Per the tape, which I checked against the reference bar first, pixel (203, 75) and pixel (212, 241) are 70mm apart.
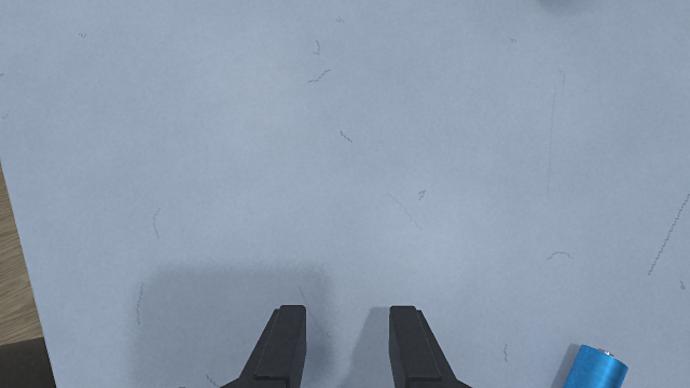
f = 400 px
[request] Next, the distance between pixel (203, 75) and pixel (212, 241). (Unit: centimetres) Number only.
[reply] 7
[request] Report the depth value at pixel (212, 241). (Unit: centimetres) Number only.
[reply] 15.4
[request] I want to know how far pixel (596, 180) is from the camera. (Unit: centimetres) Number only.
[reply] 15.5
